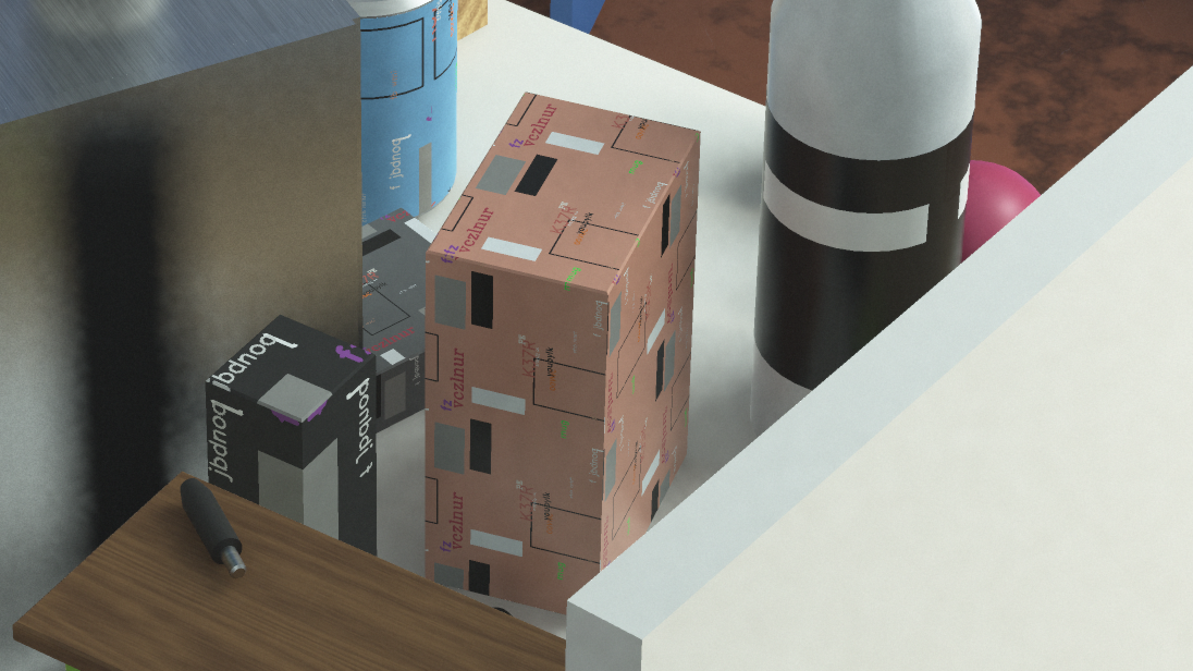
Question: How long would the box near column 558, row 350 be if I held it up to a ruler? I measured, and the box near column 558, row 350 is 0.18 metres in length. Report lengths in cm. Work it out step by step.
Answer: True size = 18.0 cm (given)
No estimate is needed, so the answer is 18.0 cm.
